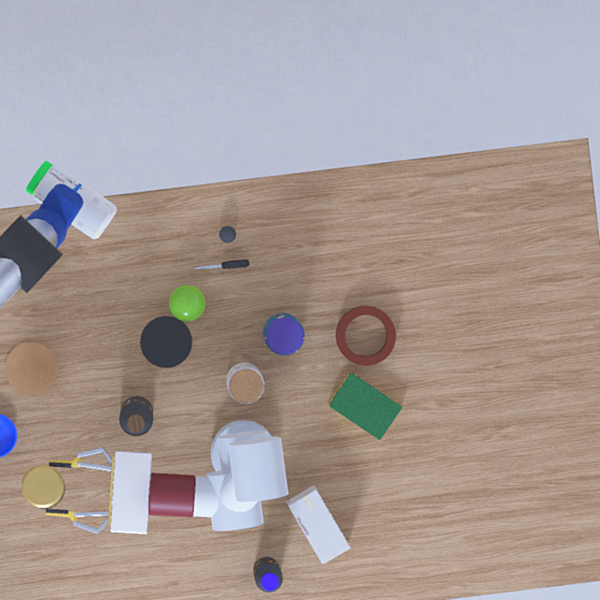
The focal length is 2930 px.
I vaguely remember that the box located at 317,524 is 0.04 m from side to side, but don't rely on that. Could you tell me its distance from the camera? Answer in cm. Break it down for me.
Physical size ≈ 5.8 cm
Endpoints: (304, 533), (332, 516)
Size in the image = √((332 - 304)² + (533 - 516)²) = 33 px
Distance from the camera = focal length · physical size / size in the image = 2930 · 5.8 / 33 = 515.0 cm
